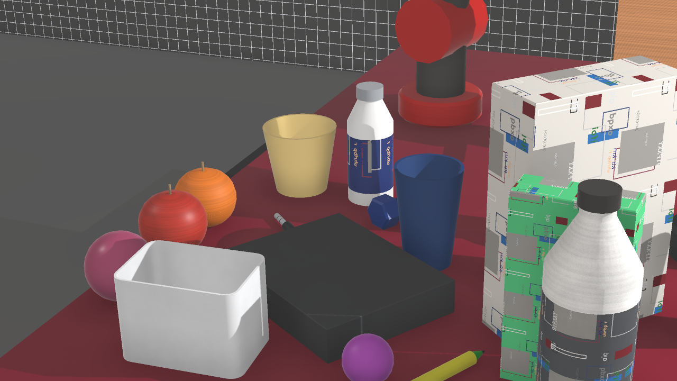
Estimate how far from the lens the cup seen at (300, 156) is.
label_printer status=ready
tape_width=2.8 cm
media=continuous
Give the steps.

Physical span ≈ 7.1 cm
Edges: (268, 155), (331, 155)
Span in the image = 331 - 268 = 63 px
Focal length ≈ 1060 px
Distance from the camera = focal length · physical span / span in the image = 1060 · 7.1 / 63 = 119.5 cm
